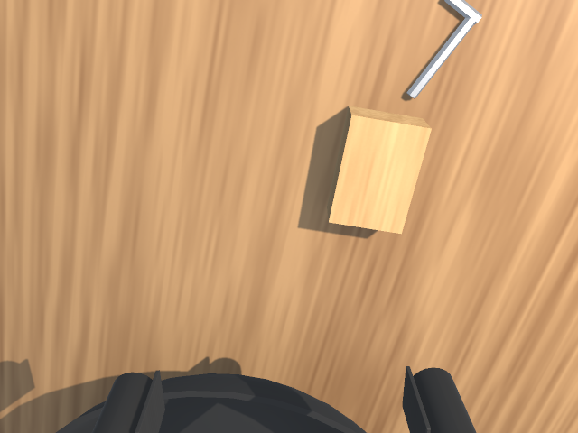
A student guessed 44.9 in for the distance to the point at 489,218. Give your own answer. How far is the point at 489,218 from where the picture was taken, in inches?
about 8.5 in
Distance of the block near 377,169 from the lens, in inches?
about 7.6 in
